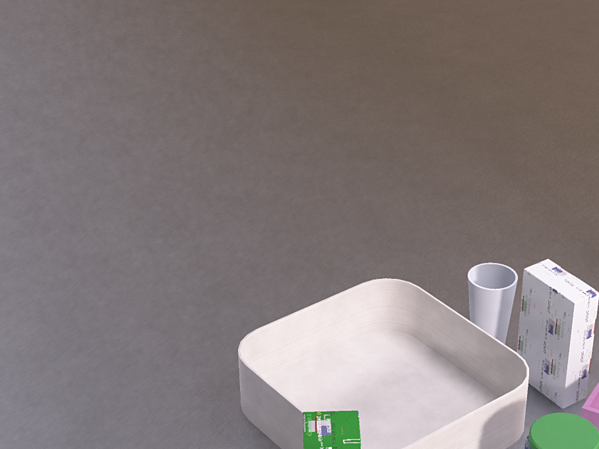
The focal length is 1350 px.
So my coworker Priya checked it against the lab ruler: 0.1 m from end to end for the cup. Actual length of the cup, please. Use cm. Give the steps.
True span = 10.0 cm, as given
There's nothing to calculate: the length is 10.0 cm.
